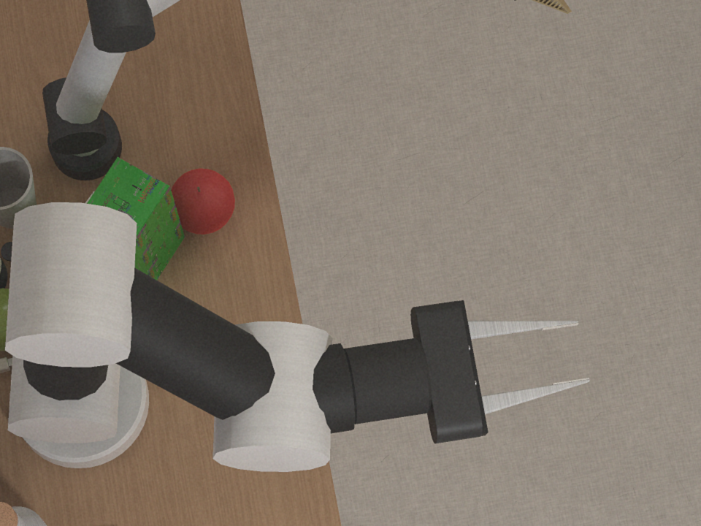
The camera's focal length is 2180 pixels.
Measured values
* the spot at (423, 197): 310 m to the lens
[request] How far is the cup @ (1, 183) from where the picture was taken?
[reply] Roughly 2.37 m from the viewpoint.
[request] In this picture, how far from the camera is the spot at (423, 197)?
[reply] Roughly 3.35 m. The 310 m figure must have the wrong number or unit.
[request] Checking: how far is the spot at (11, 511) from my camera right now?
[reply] 2.04 m, roughly.
